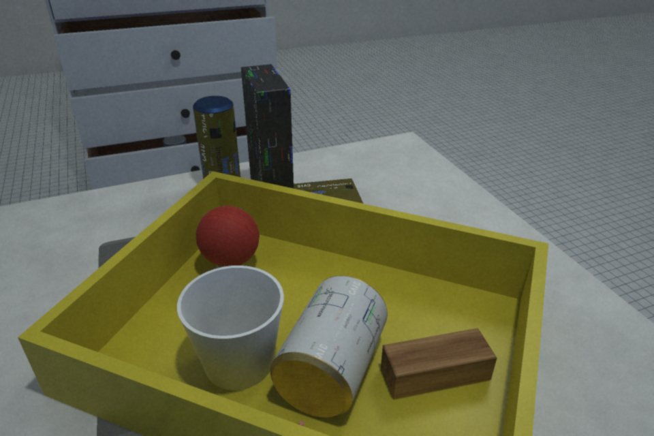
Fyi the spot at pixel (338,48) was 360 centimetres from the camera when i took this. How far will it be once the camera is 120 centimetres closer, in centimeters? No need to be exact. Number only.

240

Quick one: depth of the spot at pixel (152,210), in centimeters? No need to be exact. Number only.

74

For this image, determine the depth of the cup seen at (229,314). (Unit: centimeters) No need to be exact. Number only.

52

